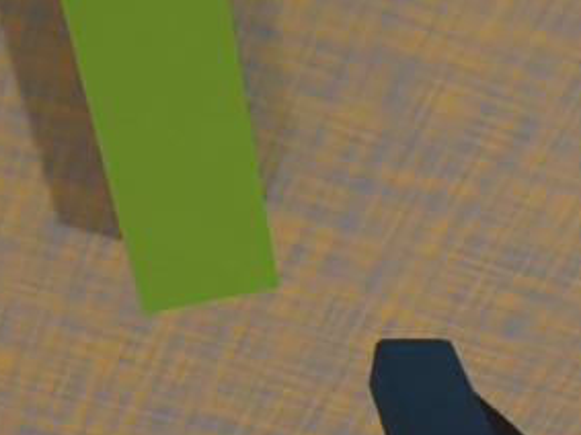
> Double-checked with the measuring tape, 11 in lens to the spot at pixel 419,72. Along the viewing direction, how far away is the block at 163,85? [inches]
It's 9.1 in away.
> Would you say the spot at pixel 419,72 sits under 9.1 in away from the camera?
no
